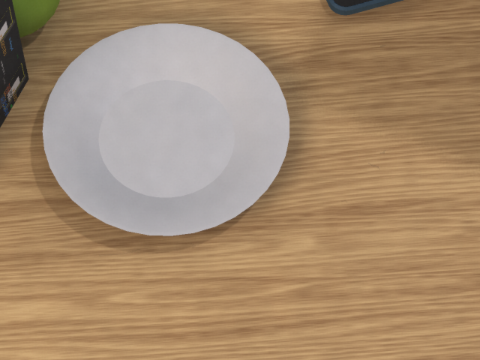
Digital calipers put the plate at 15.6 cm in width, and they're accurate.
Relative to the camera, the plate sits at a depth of 87.1 cm.
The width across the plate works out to 15.6 cm.
